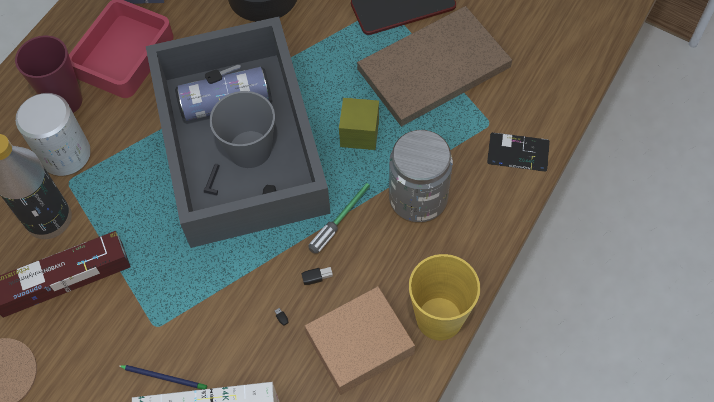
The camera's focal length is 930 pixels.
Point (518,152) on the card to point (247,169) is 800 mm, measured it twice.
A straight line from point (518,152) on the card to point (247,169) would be 800 mm long.
